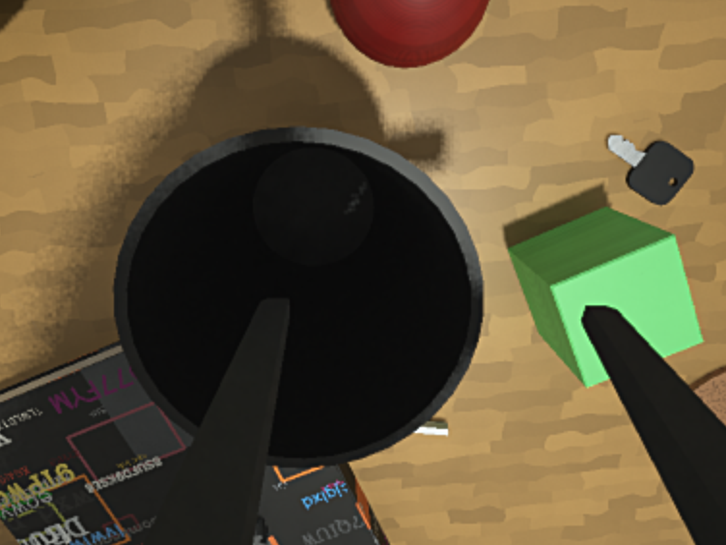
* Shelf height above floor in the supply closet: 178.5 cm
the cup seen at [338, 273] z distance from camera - 21.6 cm
